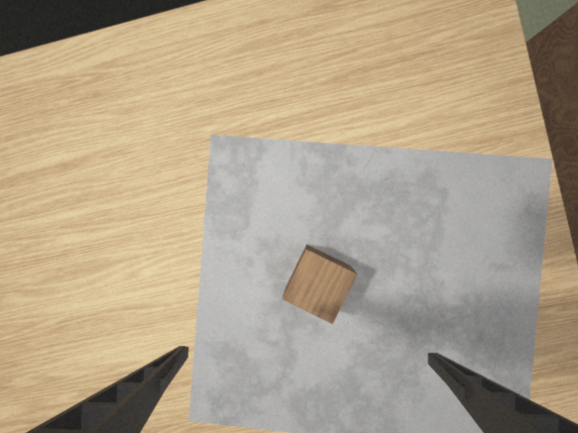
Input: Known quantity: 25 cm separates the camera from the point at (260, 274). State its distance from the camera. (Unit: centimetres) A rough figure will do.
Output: 25 cm
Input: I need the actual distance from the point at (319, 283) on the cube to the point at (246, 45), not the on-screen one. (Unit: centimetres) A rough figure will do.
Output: 18 cm
